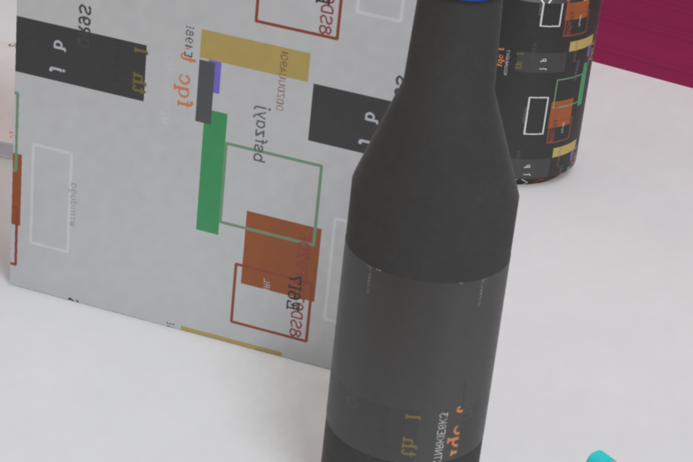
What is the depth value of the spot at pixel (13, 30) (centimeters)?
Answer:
117.6 centimeters
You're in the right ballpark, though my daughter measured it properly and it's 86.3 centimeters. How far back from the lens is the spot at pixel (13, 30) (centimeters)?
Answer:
86.3 centimeters
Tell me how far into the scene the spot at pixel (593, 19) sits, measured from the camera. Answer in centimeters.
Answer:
75.1 centimeters
